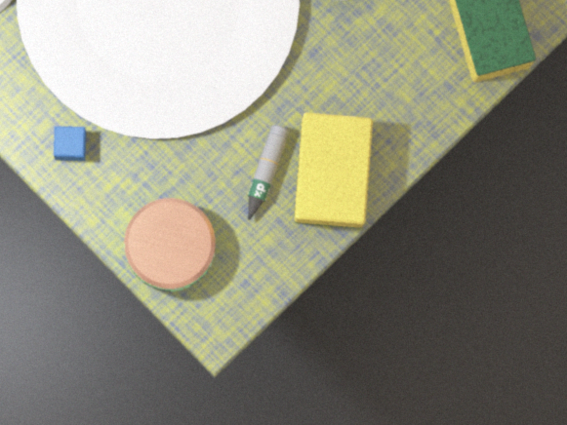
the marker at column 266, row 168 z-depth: 2.16 m
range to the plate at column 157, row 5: 2.19 m
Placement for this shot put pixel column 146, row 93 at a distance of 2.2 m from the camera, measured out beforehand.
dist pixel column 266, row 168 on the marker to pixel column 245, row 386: 0.67 m
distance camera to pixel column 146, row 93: 2.2 m
